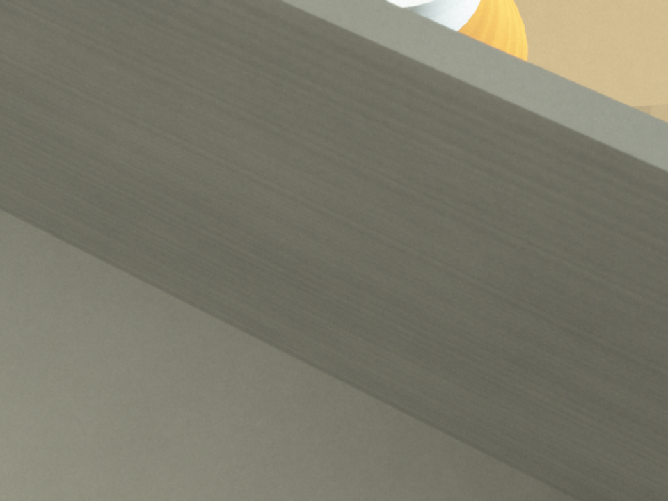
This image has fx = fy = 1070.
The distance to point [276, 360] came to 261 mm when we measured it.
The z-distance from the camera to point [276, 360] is 261 mm.
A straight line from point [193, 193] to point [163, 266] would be 68 mm long.
